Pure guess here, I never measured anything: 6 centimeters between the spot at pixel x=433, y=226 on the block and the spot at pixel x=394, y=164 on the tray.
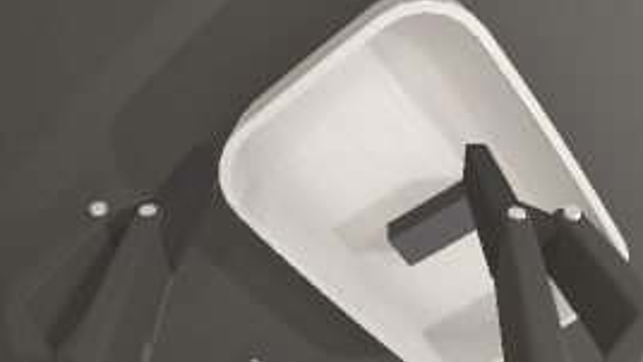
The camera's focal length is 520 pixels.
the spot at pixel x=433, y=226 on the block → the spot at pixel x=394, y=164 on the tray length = 5 centimeters
